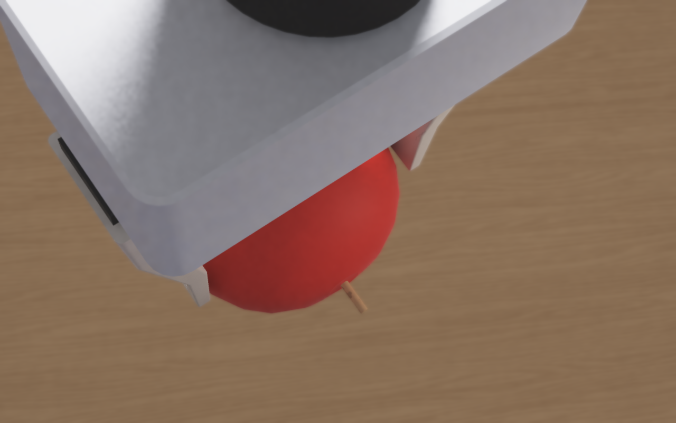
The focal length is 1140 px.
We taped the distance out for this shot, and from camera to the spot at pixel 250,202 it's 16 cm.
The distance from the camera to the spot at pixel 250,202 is 16 cm.
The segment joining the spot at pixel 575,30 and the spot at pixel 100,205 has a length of 146.4 cm.
